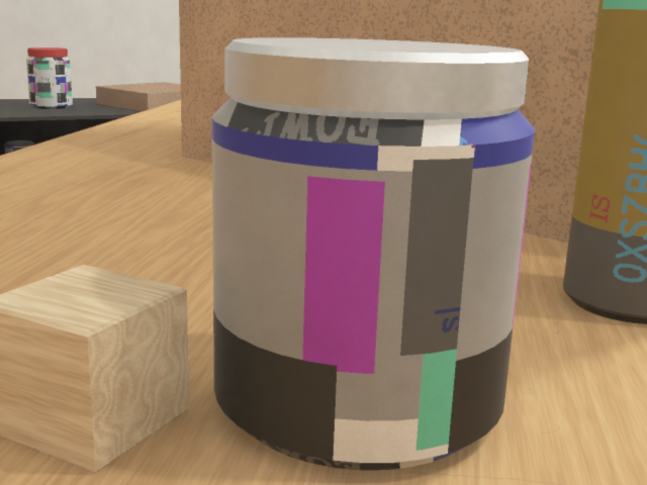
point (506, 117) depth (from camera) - 19 centimeters.
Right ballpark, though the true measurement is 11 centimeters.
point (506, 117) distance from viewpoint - 11 centimeters.
